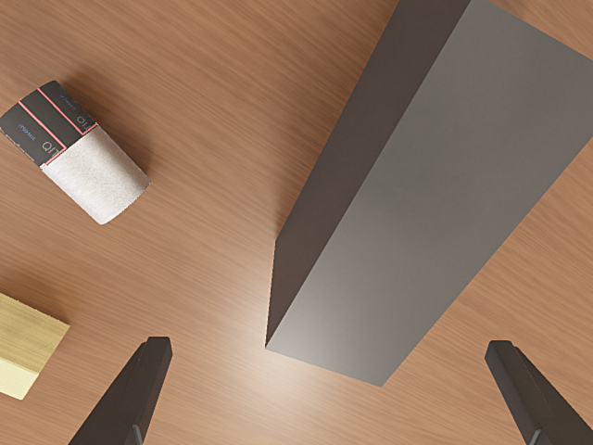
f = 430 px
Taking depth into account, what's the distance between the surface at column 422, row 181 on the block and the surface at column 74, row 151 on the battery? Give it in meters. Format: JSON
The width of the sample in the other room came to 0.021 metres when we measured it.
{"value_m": 0.15}

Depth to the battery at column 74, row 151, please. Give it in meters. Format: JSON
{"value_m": 0.19}

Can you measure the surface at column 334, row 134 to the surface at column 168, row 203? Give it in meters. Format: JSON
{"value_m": 0.1}

